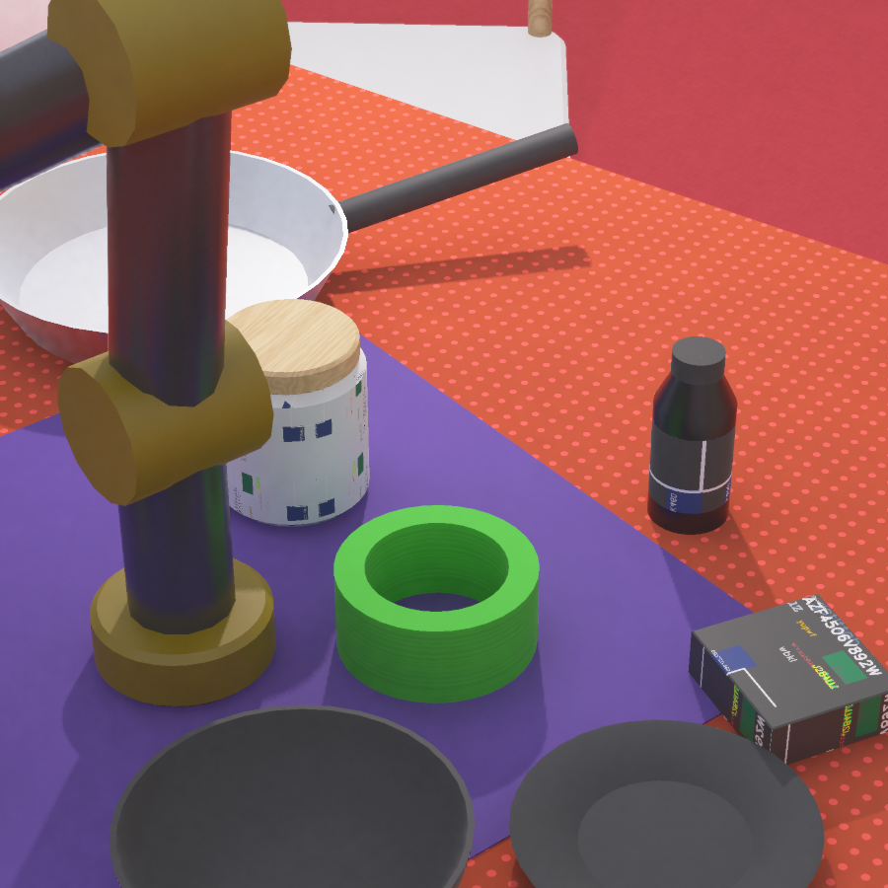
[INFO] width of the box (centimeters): 8.6
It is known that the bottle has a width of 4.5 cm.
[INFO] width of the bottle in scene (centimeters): 4.5
